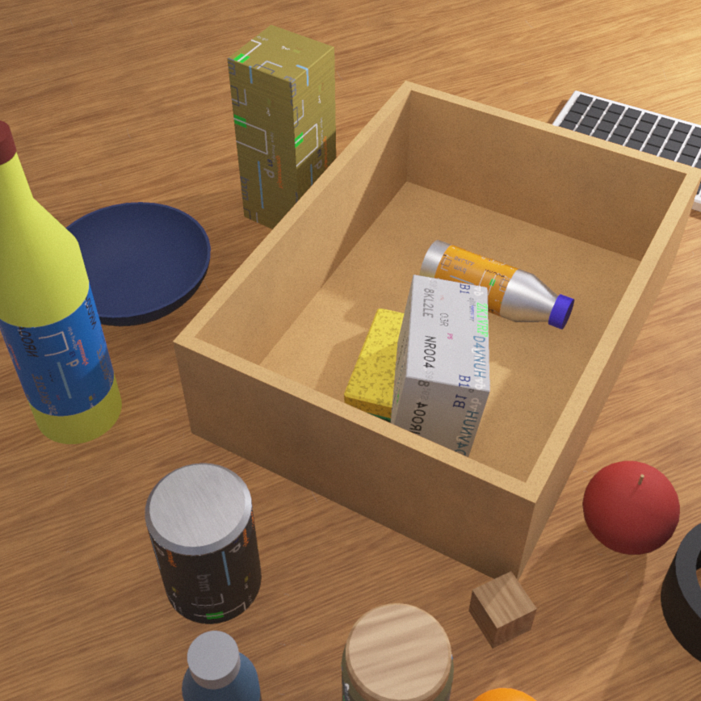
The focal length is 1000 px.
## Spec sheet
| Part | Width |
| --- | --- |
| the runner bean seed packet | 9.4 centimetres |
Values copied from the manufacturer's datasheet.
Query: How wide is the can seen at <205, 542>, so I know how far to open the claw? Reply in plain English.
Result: Roughly 7.1 centimetres.
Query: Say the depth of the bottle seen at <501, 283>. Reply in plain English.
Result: Maybe 91.6 centimetres.
